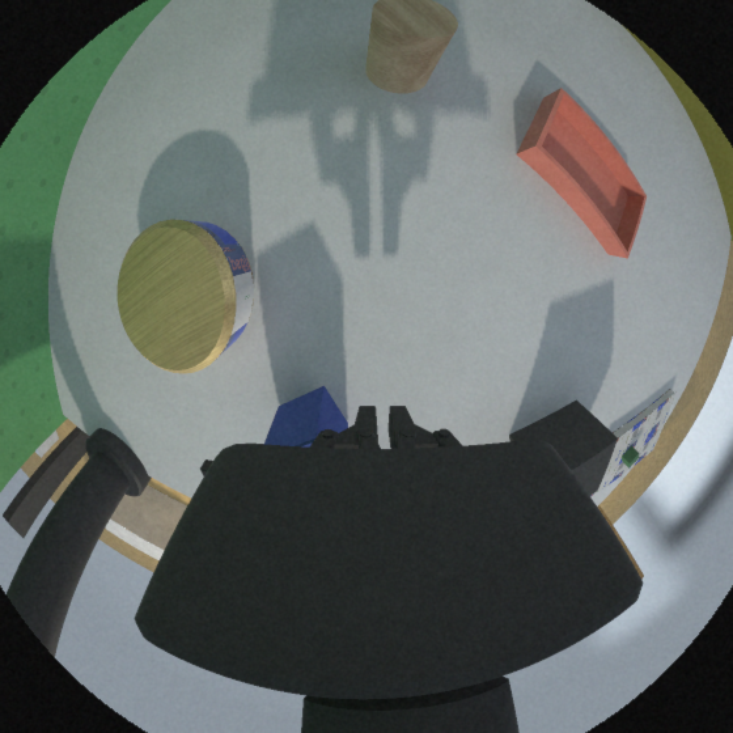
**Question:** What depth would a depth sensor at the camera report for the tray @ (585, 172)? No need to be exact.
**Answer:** 11 centimetres

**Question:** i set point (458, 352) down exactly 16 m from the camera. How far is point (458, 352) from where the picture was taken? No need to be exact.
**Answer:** That 16 m doesn't fit this picture. I'd estimate 16 centimetres.

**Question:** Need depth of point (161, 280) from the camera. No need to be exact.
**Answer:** 10 centimetres

